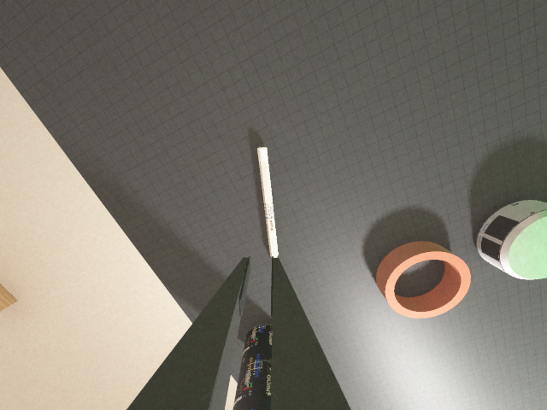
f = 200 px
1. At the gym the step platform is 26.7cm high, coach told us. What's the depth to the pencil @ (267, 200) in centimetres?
22.3cm.
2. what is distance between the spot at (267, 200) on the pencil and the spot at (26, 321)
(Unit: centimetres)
245.8cm.
